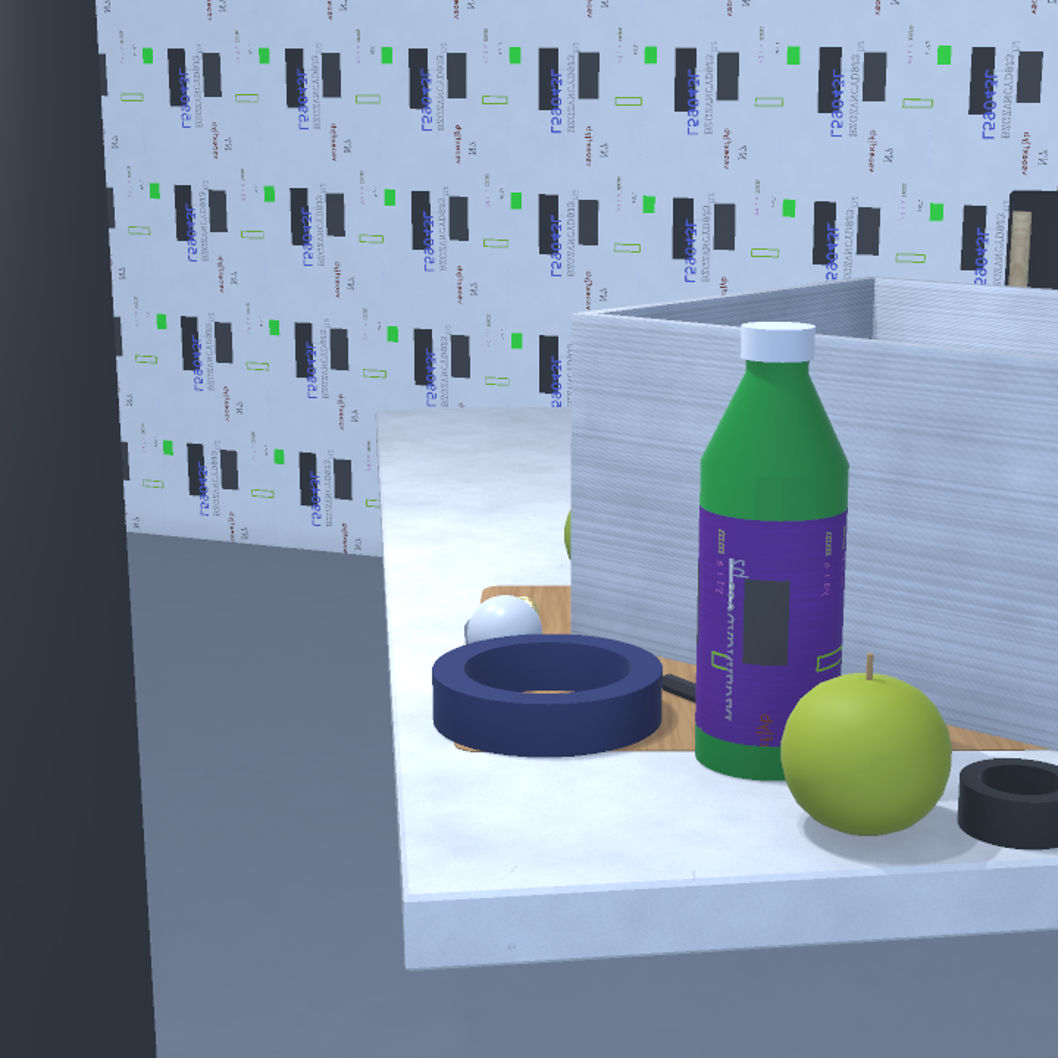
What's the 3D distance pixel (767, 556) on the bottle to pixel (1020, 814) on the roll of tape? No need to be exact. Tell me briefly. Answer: Straight line: 6 in.
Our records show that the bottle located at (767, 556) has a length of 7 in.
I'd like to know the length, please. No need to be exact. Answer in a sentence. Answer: It's 7 in.
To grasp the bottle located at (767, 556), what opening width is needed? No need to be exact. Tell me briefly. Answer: 2 in
